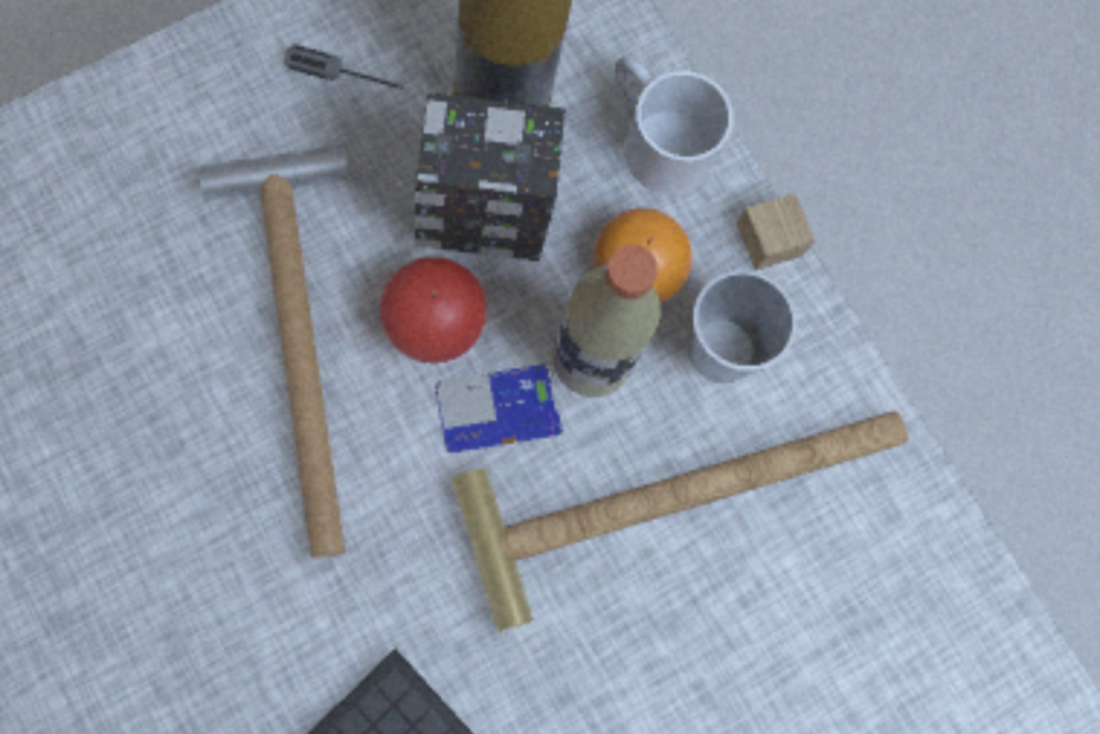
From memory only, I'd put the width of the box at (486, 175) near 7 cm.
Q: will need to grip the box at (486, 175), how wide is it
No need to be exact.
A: 9 cm.
